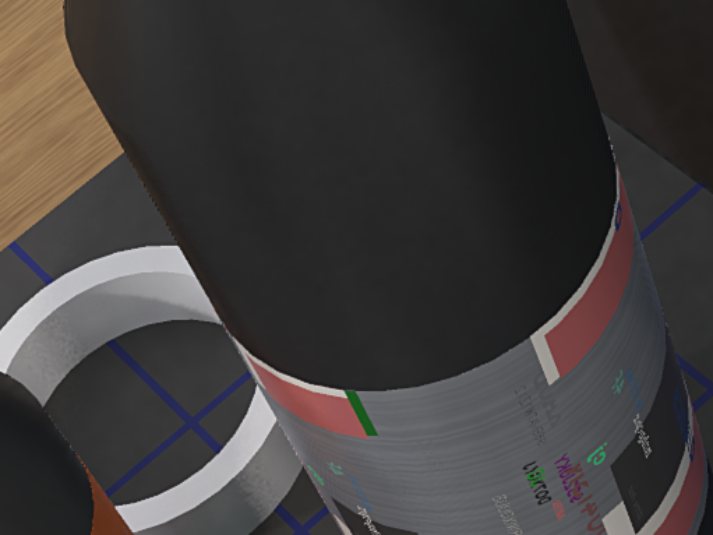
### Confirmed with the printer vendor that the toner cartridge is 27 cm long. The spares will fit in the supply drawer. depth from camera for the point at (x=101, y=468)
67.4 cm

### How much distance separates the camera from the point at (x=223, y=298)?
46.6 cm

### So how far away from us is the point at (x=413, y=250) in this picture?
43.5 cm

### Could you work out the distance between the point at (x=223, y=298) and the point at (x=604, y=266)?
7.6 cm

